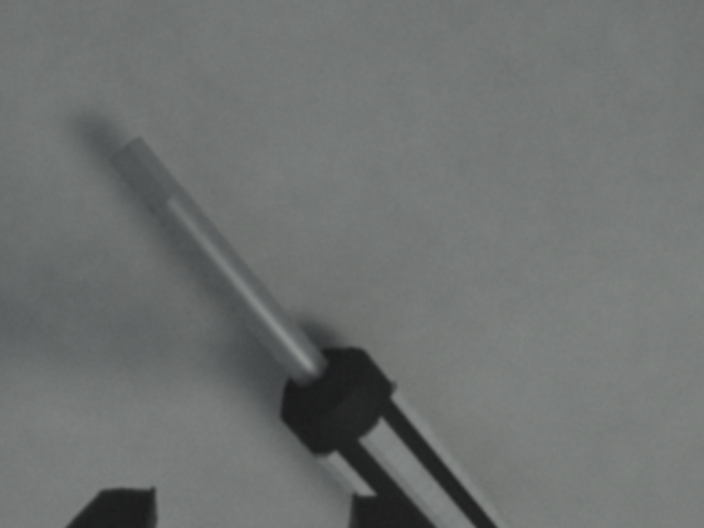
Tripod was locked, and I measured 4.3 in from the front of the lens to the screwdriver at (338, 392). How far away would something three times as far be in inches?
12.9

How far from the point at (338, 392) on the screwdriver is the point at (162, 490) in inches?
1.9

